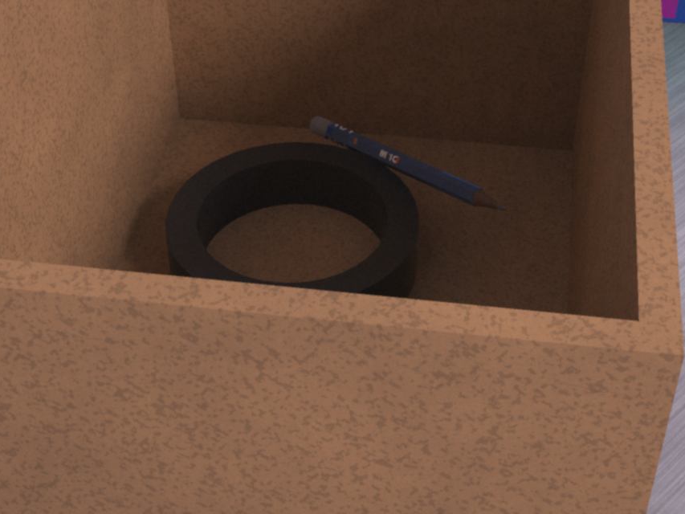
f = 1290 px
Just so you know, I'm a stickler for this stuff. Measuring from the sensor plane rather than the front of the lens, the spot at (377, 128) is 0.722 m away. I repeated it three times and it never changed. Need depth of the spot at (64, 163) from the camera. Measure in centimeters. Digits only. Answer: 55.2
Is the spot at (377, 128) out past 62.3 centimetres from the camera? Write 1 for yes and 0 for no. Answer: 1
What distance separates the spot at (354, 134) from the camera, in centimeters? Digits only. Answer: 66.9
